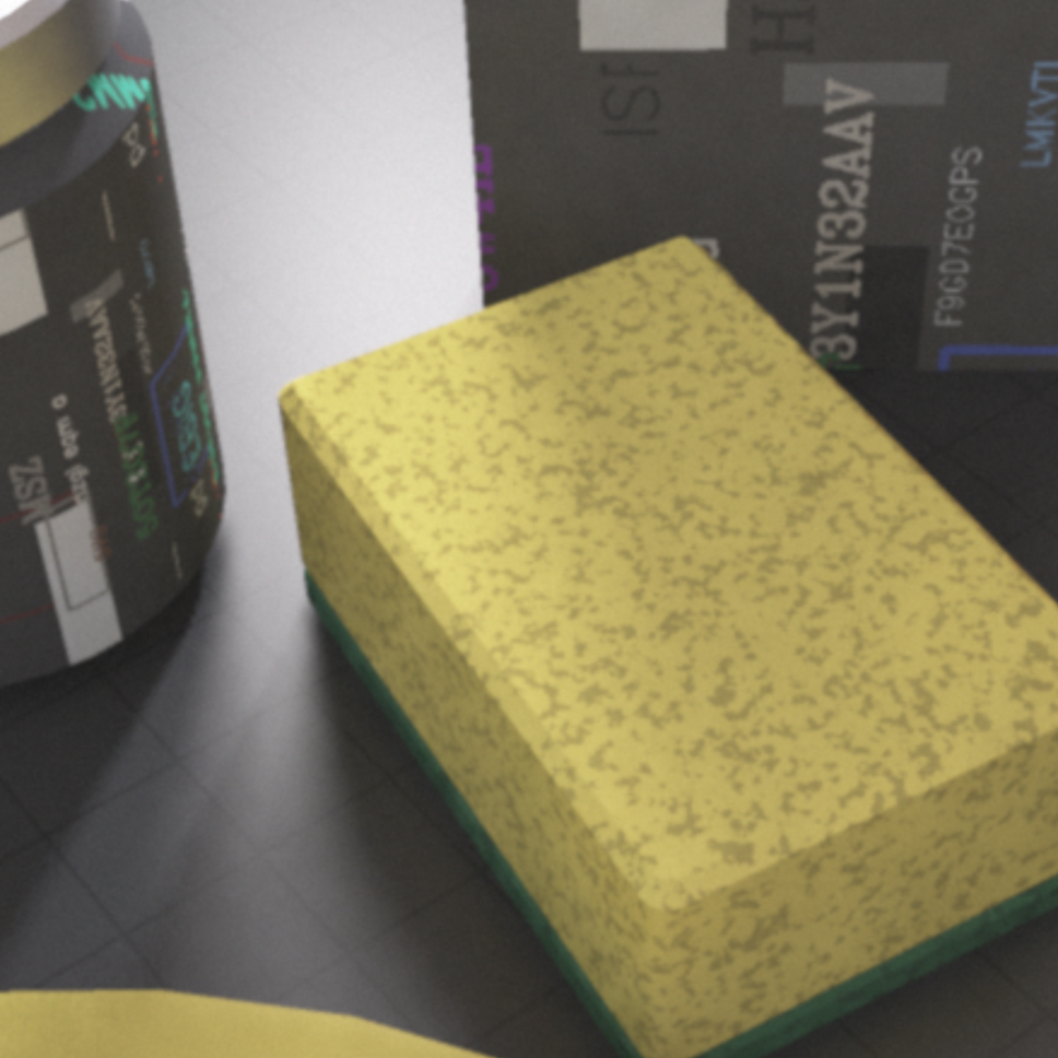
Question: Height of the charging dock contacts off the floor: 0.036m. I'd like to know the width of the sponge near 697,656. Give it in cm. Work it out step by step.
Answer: Distance from the camera ≈ 29.1 cm
Opposite edges: (447, 800), (927, 473)
Apparent size = √((927 − 447)² + (800 − 473)²) = 581 px
Focal length ≈ 2390 px
True size = distance from the camera × apparent size / focal length = 29.1 × 581 / 2390 = 7.1 cm
